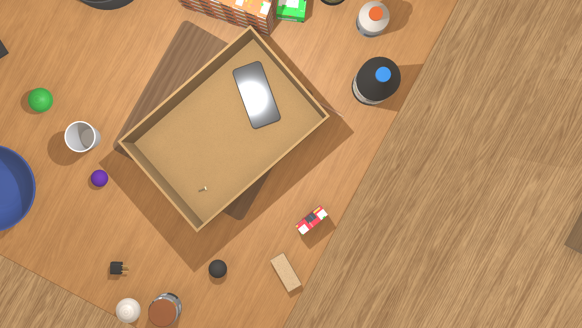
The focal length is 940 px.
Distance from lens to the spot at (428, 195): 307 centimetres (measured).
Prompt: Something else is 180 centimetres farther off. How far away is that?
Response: That comes to 487 centimetres.

